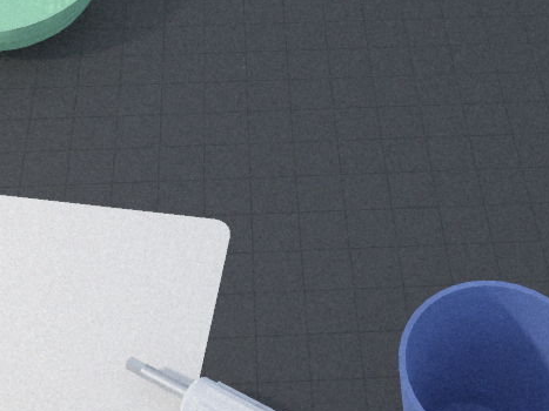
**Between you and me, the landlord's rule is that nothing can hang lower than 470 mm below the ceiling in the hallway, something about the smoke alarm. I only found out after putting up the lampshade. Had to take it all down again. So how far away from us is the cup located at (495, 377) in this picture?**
528 mm

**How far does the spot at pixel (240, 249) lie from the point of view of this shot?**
618 mm

